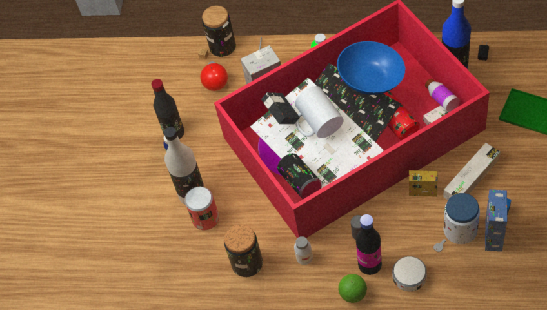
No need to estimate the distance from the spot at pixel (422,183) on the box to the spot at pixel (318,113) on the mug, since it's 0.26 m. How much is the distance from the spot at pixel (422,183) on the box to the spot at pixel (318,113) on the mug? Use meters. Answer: 0.26 m
